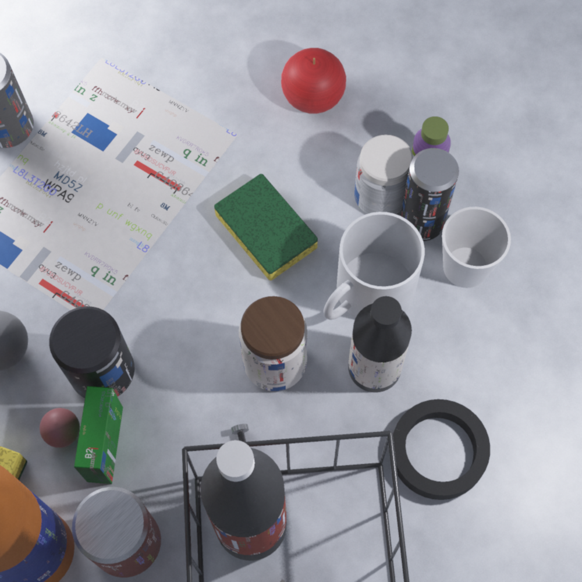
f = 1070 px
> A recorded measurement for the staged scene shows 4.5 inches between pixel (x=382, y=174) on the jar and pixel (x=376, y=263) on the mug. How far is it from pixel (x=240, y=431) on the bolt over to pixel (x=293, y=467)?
about 2.8 inches
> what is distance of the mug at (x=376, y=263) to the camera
about 49.5 inches
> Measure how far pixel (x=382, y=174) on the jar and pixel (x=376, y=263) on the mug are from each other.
4.5 inches
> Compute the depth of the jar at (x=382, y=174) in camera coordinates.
about 47.1 inches
